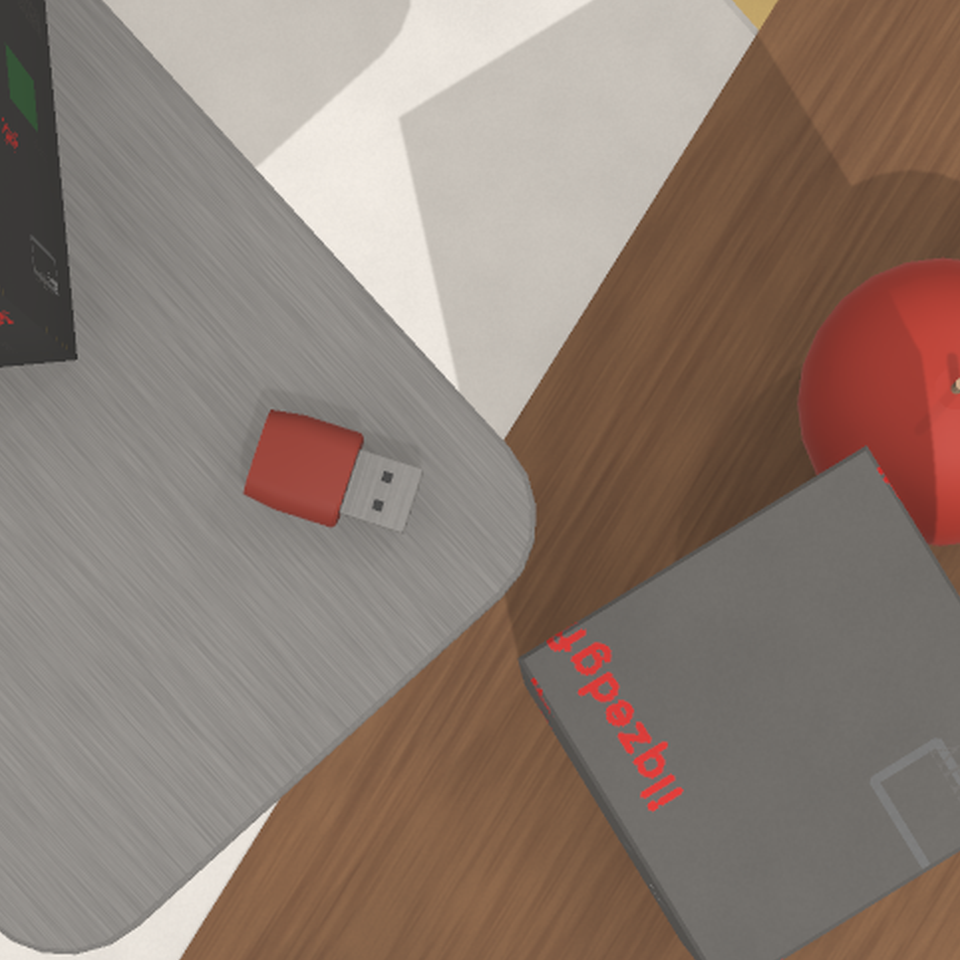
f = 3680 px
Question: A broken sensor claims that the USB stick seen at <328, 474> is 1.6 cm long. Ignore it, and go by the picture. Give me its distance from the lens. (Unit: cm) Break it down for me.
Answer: True size ≈ 2.9 cm
Edge pixels: (255, 451), (412, 501)
Size in the image = sqrt((412 - 255)^2 + (501 - 451)^2) = 165 px
Depth = focal length * true size / size in the image = 3680 * 2.9 / 165 = 64.7 cm
